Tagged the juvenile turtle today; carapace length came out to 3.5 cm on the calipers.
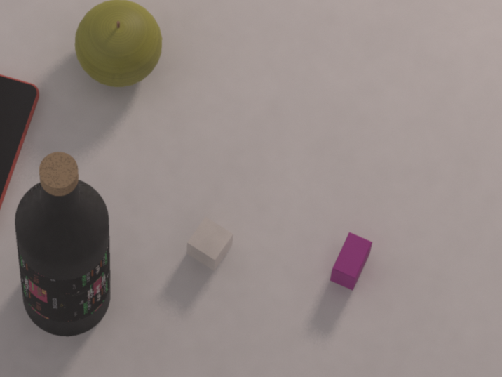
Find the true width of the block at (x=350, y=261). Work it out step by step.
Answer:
Distance ≈ 251.9 cm
Edge pixels: (338, 255), (363, 267)
Span in the image = √((363 - 338)² + (267 - 255)²) = 28 px
Focal length ≈ 2940 px
True span = distance × span in the image / focal length = 251.9 × 28 / 2940 = 2.4 cm
